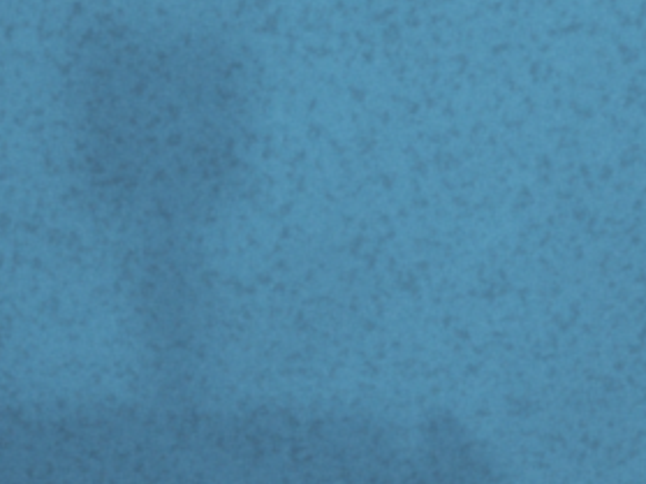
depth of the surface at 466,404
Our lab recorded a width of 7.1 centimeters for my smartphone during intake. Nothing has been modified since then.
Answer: about 17.5 centimeters
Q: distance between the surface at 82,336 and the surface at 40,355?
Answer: about 1.2 centimeters
